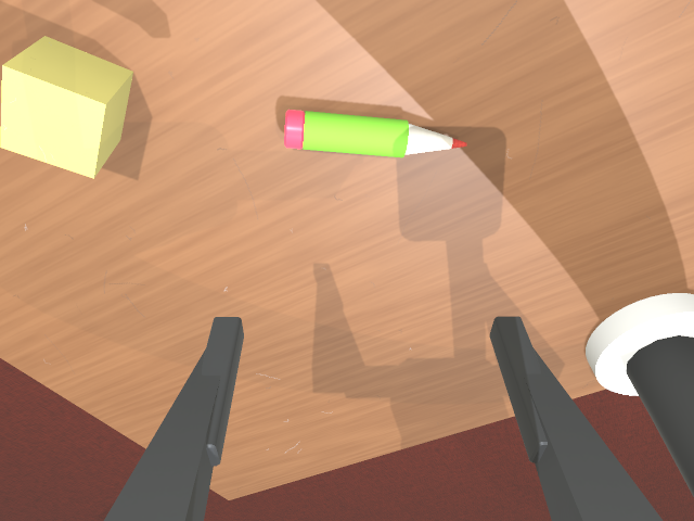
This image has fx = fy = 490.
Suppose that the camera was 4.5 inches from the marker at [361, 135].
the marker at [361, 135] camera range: 4.5 inches
